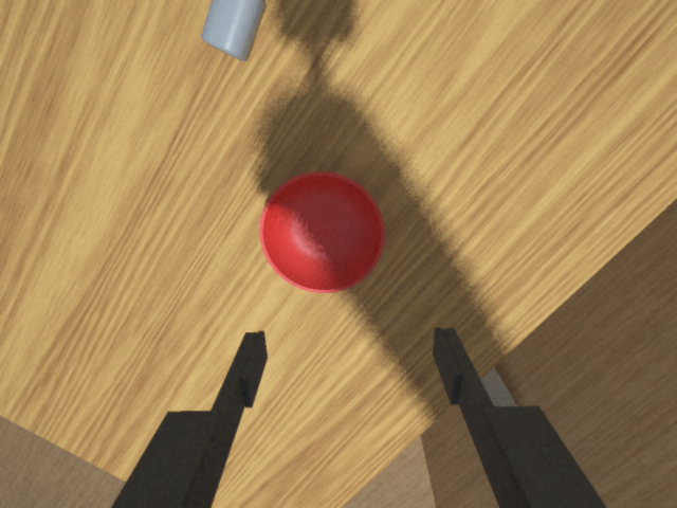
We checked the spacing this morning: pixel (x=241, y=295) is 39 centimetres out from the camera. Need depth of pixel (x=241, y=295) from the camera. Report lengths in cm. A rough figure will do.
39 centimetres
